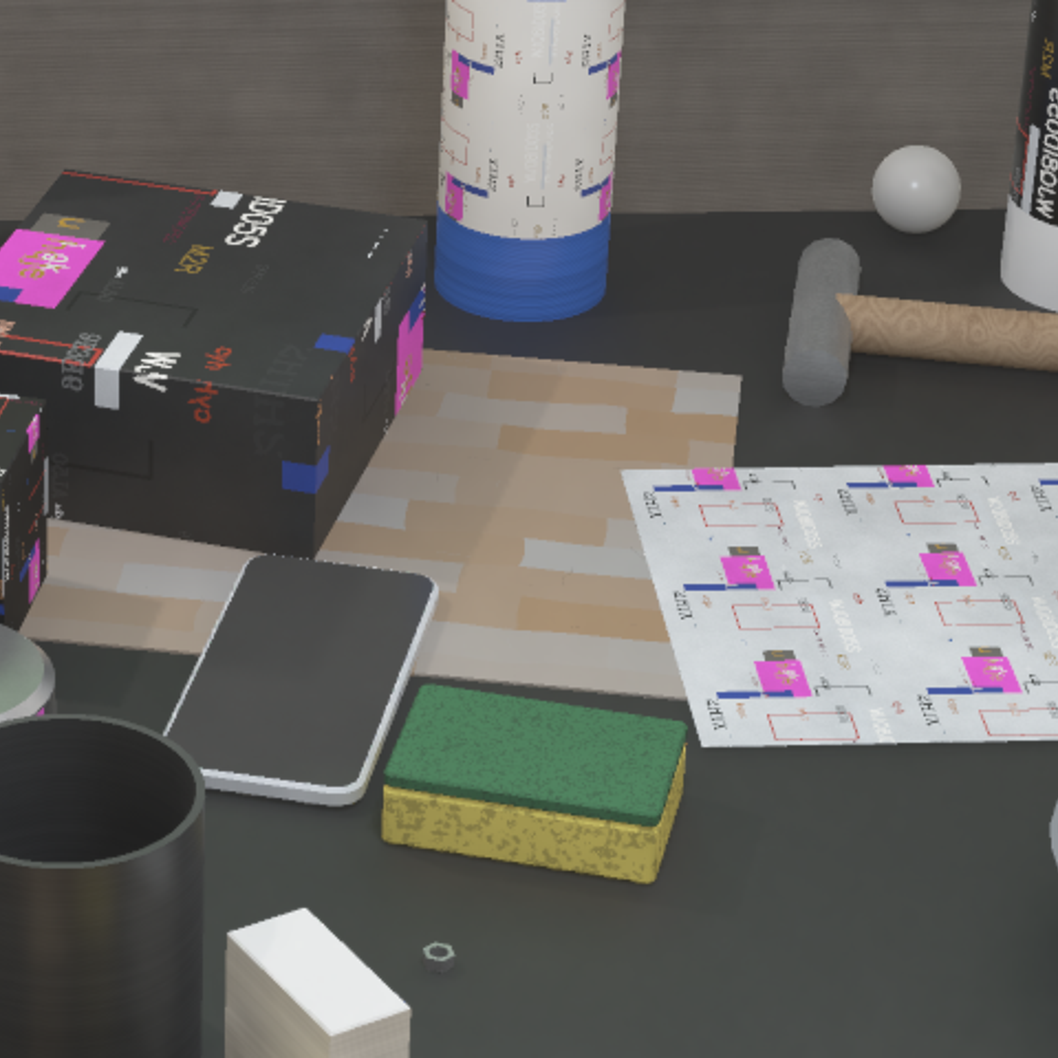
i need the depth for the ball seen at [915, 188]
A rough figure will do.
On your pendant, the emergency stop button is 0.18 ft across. 6 ft
